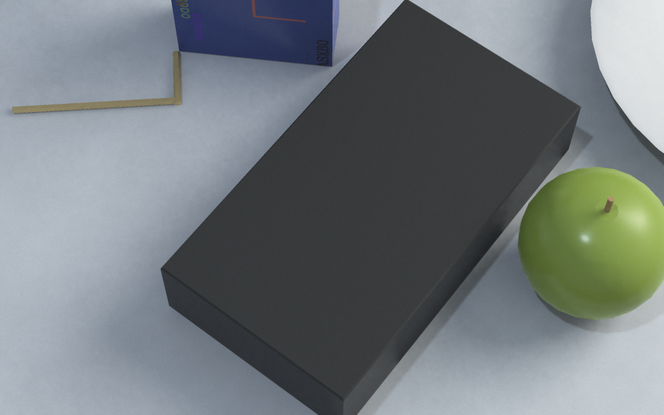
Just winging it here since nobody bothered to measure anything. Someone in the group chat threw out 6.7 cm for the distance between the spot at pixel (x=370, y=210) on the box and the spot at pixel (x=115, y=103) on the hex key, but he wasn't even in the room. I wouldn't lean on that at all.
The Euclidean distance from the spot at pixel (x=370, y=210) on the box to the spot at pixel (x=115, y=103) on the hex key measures 14.4 cm.
